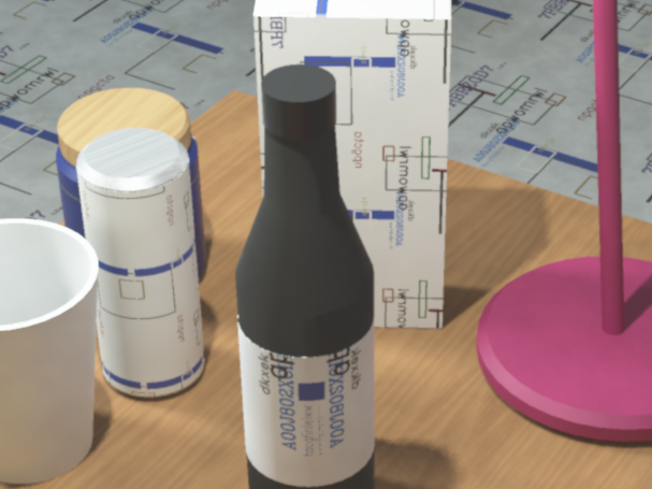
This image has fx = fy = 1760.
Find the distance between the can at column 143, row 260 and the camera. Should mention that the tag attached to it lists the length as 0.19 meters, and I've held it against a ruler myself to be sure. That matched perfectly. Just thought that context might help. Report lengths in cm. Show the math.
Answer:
Real size = 19.0 cm (given)
Endpoints: (128, 128), (161, 395)
Size in the image = √((161 − 128)² + (395 − 128)²) = 269 px
Distance from the camera = focal length × real size / size in the image = 1760 × 19.0 / 269 = 124.3 cm
